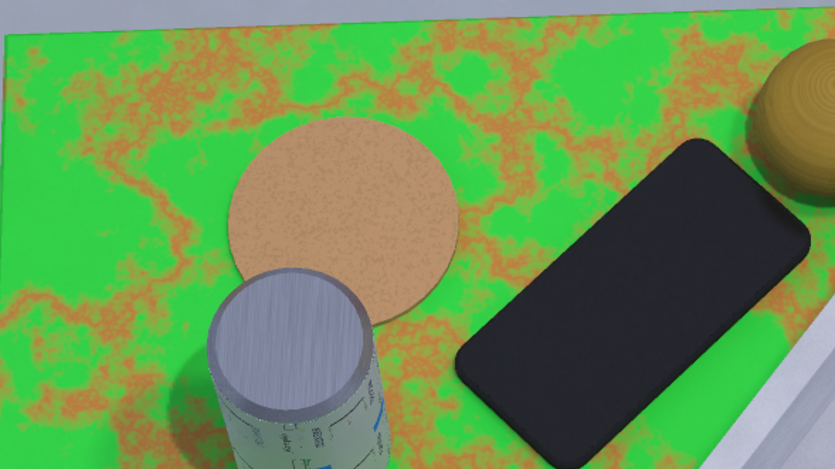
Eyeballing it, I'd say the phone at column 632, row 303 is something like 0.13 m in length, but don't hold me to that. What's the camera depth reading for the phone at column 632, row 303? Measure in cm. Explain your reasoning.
Real size ≈ 15.3 cm
Edges: (506, 421), (758, 184)
Size in the image = sqrt((758 - 506)^2 + (421 - 184)^2) = 346 px
Focal length ≈ 3530 px
Distance from the camera = focal length * real size / size in the image = 3530 * 15.3 / 346 = 156.1 cm
